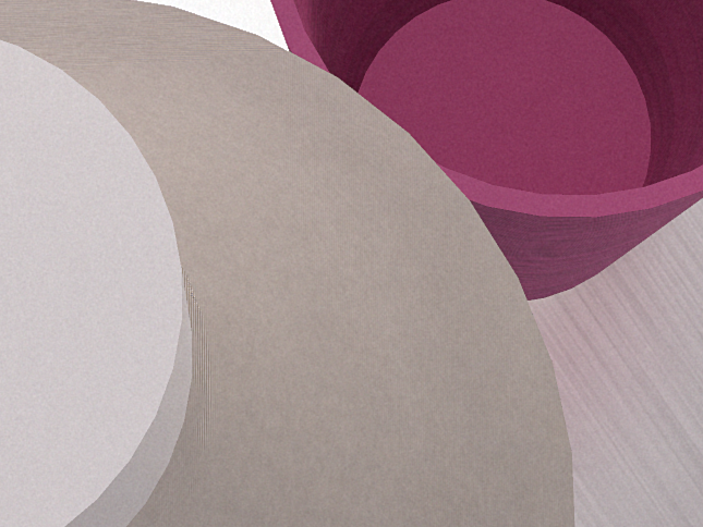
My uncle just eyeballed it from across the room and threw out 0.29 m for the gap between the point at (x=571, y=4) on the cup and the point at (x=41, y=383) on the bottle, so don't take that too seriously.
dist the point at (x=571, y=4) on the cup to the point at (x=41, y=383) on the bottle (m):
0.335
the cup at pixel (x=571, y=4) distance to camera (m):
0.462
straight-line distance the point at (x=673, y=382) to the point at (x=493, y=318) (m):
0.25
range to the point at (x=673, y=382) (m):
0.453
